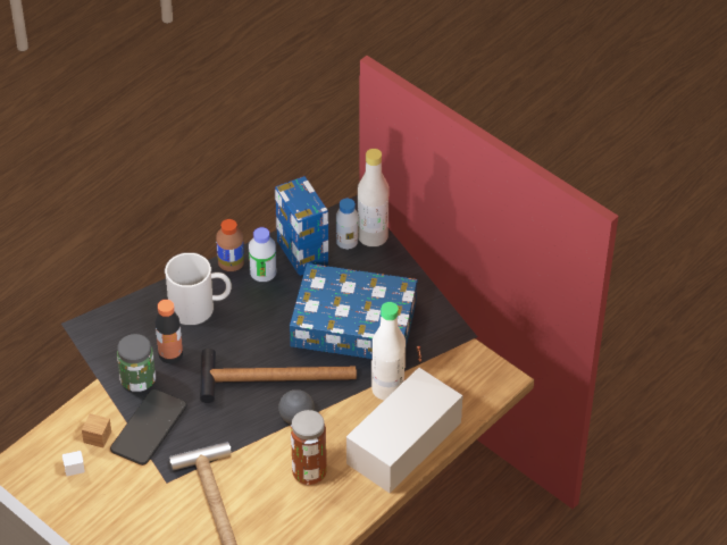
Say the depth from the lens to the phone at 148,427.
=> 3.94m
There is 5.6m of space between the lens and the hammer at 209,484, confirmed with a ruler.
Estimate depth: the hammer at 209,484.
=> 5.6m
